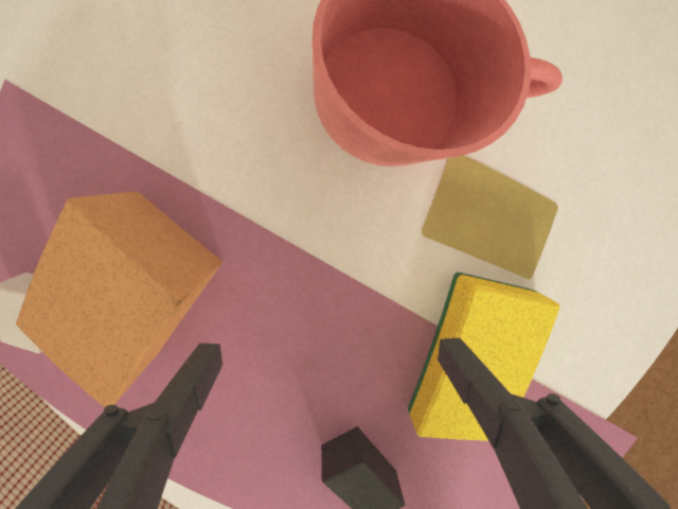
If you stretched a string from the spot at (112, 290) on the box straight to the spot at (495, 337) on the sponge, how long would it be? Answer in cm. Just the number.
19.6

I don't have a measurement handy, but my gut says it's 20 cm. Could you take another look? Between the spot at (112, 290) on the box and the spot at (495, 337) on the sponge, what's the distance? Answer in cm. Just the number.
19.6

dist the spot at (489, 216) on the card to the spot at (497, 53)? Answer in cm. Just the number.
10.2

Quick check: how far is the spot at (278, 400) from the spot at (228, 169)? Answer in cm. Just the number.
14.9

